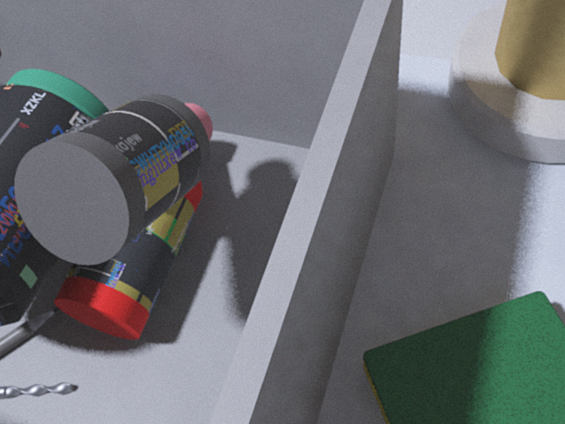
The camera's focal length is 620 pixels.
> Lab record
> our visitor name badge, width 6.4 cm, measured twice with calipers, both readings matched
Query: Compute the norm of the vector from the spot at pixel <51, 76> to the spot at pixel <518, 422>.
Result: 32.5 cm
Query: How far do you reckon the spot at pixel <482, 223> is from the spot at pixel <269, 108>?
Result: 16.4 cm
